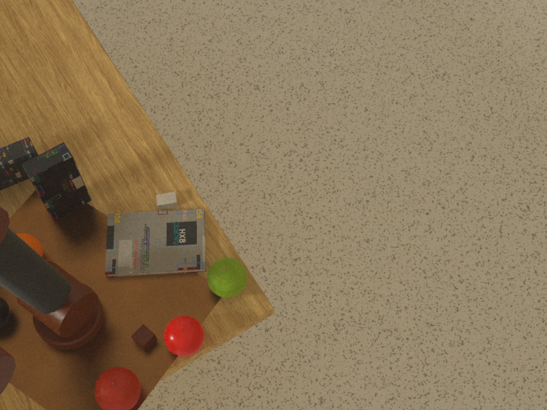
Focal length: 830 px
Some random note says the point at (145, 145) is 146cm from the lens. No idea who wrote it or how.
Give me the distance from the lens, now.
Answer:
177cm
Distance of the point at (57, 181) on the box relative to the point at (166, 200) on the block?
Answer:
22cm
